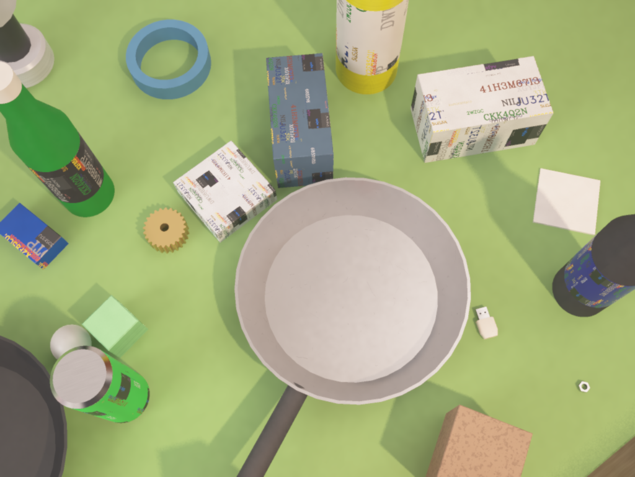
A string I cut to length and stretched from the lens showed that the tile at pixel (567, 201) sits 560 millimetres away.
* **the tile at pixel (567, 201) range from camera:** 560 millimetres
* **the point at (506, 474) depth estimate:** 433 millimetres
